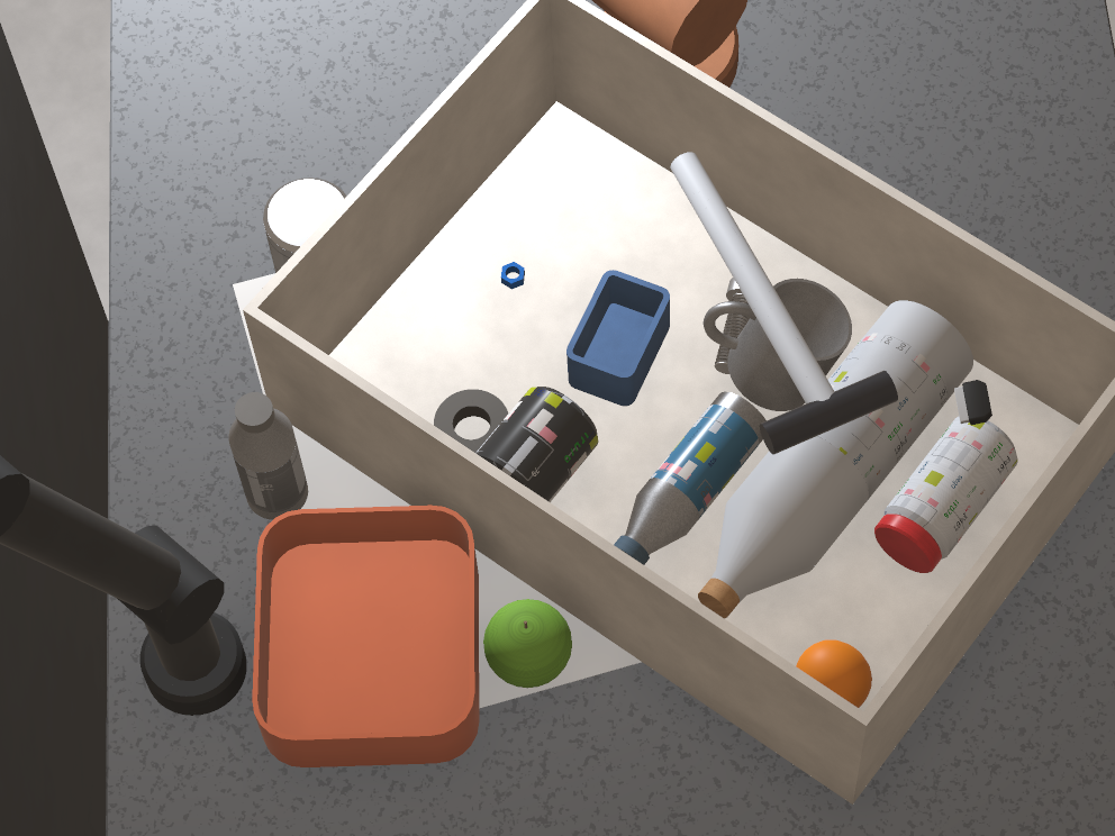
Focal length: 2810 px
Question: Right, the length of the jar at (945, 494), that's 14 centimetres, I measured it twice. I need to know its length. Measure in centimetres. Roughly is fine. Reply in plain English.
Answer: The span of the jar at (945, 494) along its longest direction is 14 centimetres.

